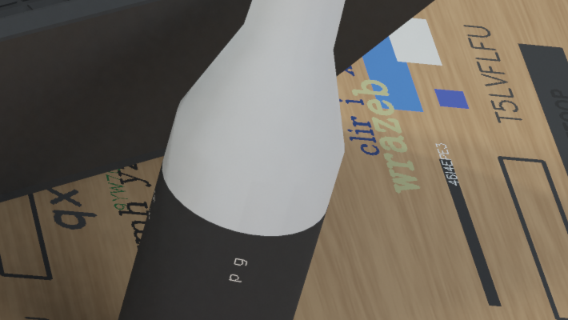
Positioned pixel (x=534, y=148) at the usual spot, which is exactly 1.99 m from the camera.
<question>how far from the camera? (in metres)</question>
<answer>1.99</answer>
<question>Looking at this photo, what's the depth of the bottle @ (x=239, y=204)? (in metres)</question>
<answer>1.69</answer>
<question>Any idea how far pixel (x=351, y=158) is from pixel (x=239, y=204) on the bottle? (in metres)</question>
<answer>0.27</answer>
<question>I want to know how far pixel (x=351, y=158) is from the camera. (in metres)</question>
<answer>1.95</answer>
